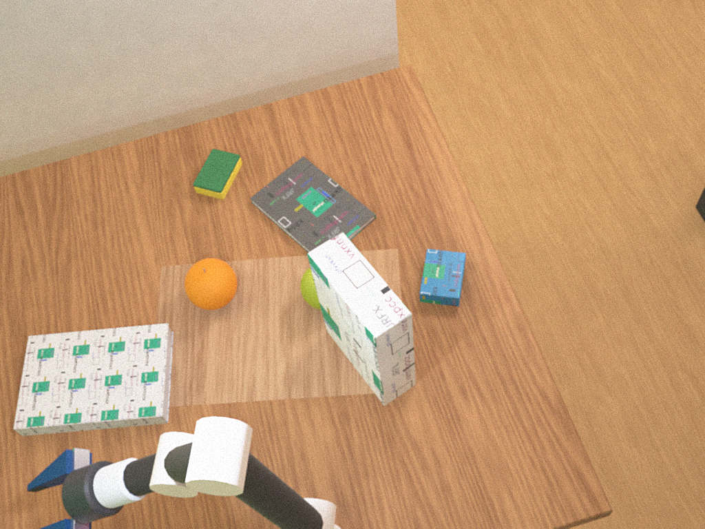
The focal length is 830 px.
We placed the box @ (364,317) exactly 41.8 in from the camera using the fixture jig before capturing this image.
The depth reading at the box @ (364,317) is 41.8 in.
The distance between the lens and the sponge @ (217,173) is 57.8 in.
